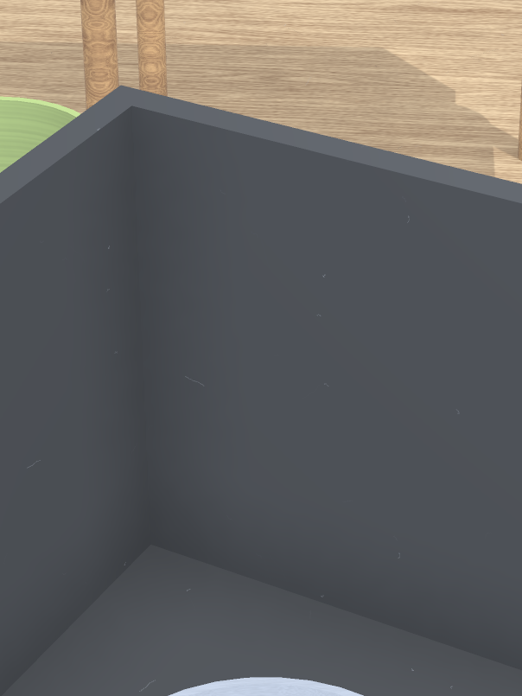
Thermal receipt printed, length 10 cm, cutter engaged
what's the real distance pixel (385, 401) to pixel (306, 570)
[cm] approx. 8 cm
